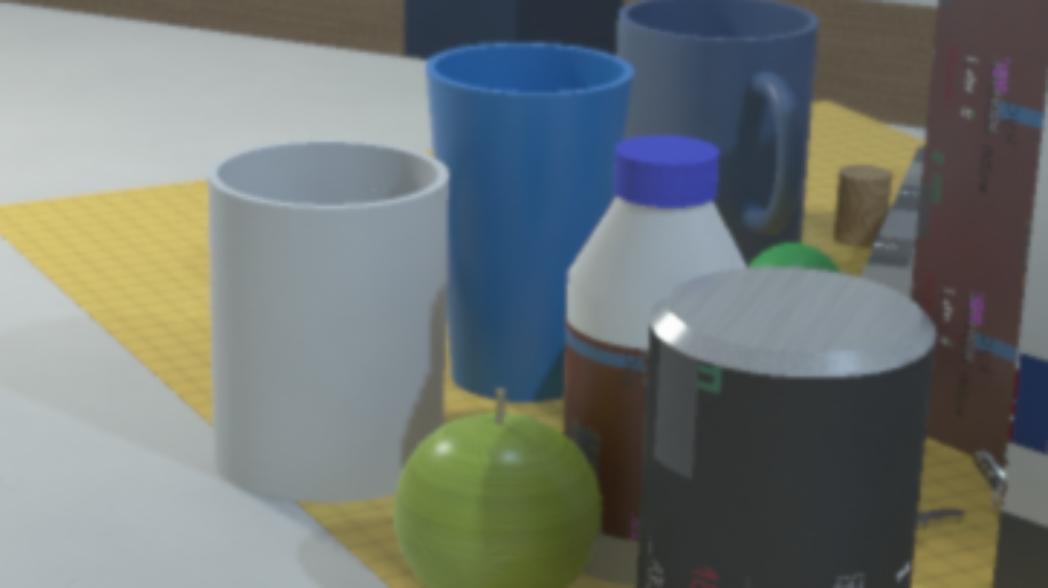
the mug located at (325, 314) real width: 7 centimetres
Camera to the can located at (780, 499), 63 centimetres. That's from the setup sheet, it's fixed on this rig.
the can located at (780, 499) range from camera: 63 centimetres
